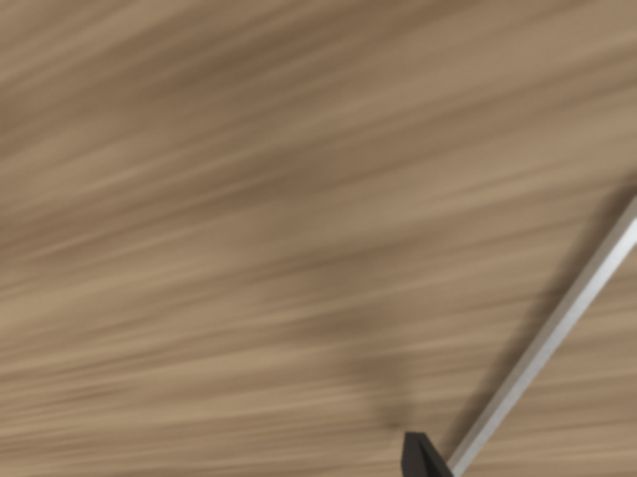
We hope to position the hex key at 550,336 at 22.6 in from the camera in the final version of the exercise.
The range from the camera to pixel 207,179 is 3.3 in.
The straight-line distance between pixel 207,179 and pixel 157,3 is 1 in.
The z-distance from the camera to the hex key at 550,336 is 3.2 in.
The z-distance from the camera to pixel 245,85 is 3 in.
